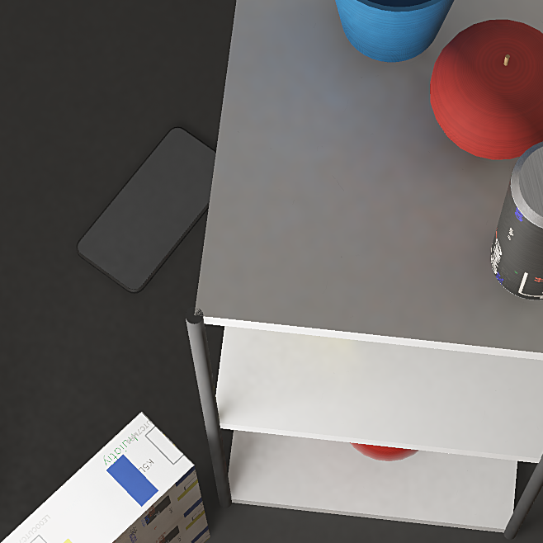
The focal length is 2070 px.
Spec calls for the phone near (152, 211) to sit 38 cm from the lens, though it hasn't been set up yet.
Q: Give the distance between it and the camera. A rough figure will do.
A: It's 183 cm away.
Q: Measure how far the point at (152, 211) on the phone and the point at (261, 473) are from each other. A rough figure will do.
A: Around 26 cm.
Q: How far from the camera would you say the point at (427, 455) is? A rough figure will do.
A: About 175 cm.
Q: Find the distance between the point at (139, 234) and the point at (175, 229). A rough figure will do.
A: Roughly 3 cm.
